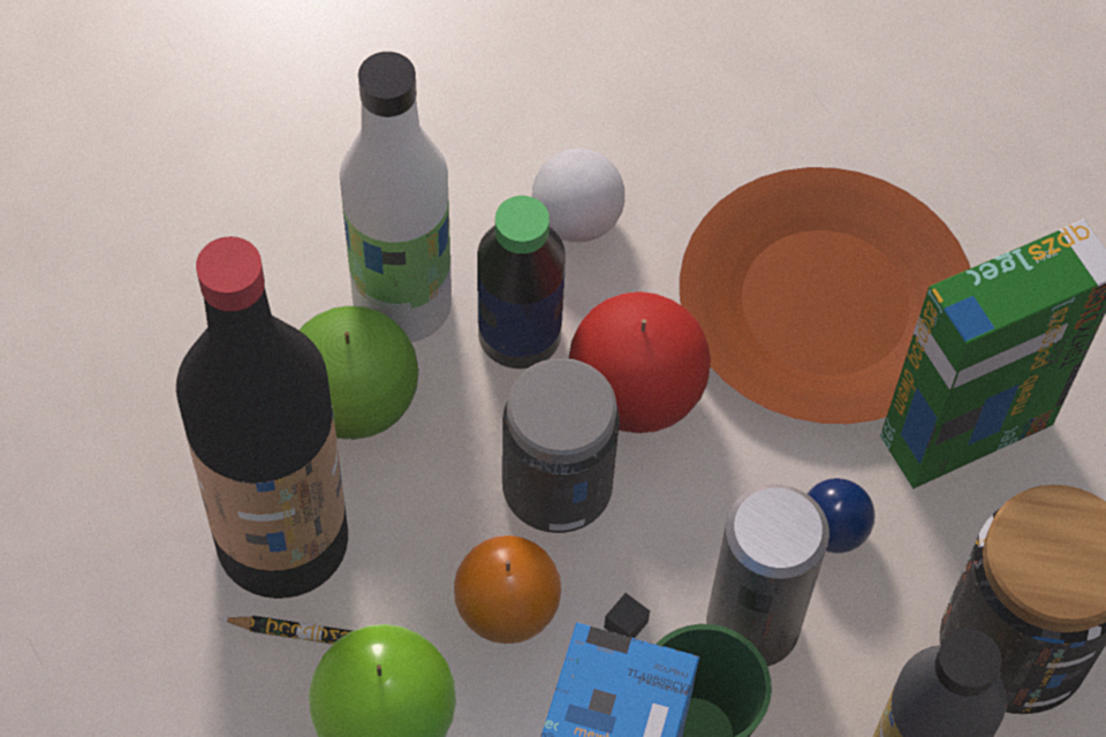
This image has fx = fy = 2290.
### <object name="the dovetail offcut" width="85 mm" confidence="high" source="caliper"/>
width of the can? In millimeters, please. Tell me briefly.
For the can, the width is 51 mm.

